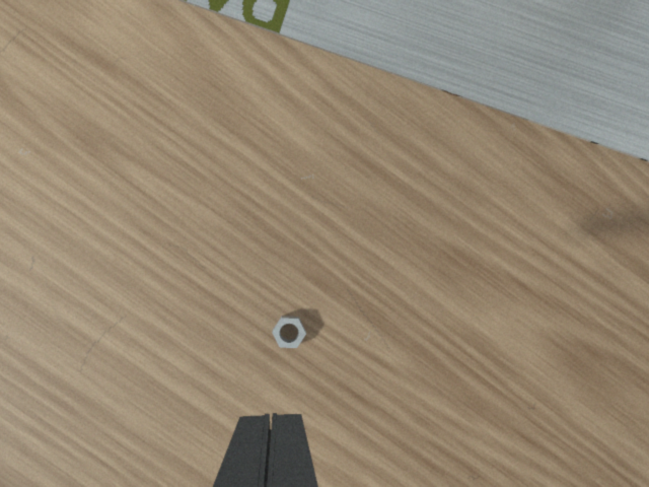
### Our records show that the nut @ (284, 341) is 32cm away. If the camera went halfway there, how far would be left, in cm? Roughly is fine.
16cm.

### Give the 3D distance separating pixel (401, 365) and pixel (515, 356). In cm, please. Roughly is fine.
About 7cm.

